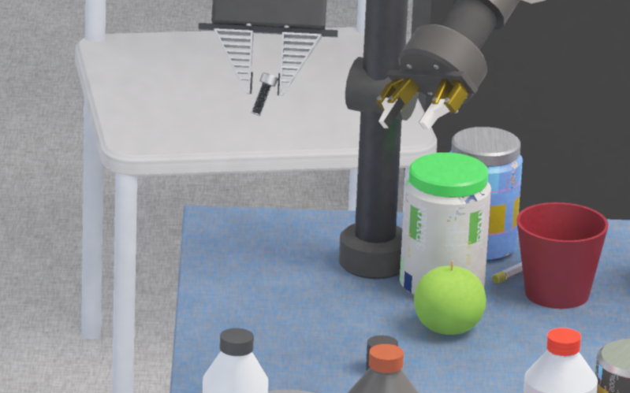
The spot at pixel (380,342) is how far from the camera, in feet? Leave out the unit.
11.4
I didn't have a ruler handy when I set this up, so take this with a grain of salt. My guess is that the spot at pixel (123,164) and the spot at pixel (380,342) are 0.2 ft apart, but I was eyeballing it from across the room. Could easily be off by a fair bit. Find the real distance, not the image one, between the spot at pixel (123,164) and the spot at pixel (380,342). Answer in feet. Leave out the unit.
4.1
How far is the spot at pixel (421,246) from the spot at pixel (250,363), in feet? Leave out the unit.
1.4
